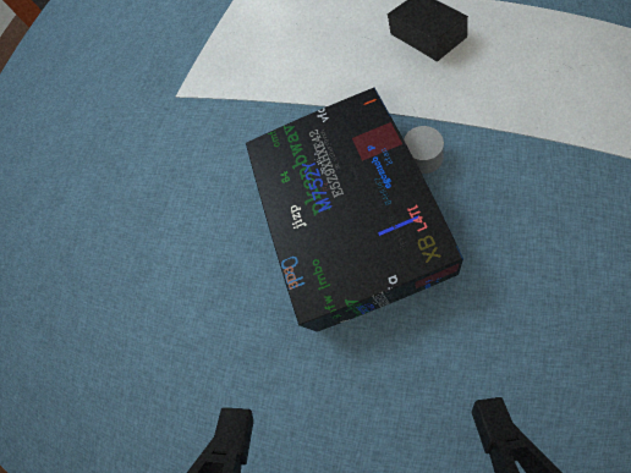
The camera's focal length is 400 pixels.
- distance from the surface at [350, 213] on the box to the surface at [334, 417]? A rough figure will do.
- 17 centimetres.
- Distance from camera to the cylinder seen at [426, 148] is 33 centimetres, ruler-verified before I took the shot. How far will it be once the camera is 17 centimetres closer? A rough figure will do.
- 16 centimetres.
